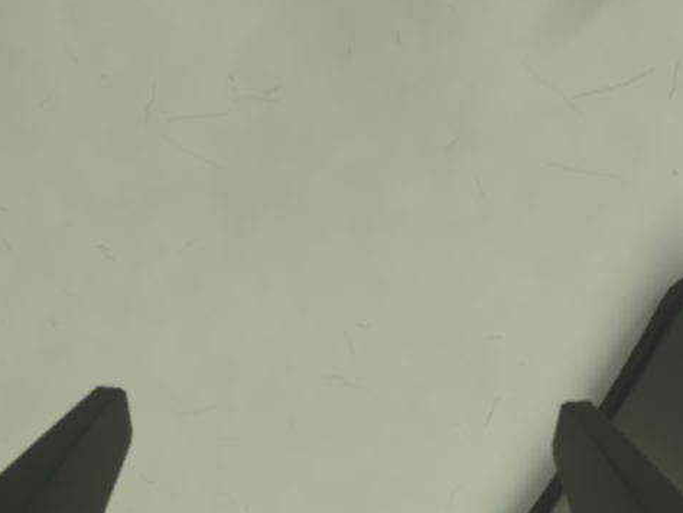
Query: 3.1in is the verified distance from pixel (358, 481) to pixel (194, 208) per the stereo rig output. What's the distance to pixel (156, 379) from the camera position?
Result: 5.7in.
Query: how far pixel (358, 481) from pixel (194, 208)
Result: 3.1in.
